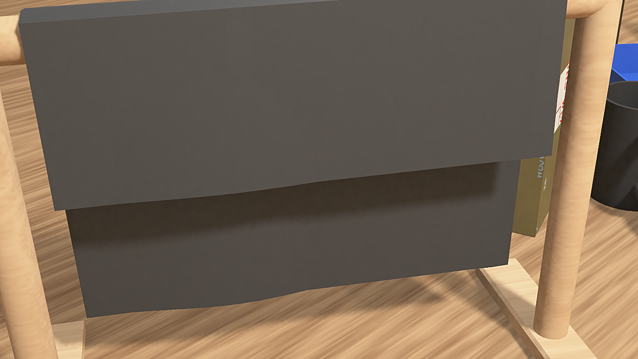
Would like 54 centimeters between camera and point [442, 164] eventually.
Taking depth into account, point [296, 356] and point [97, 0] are 92.8 centimeters apart.
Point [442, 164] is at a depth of 39.1 centimeters.
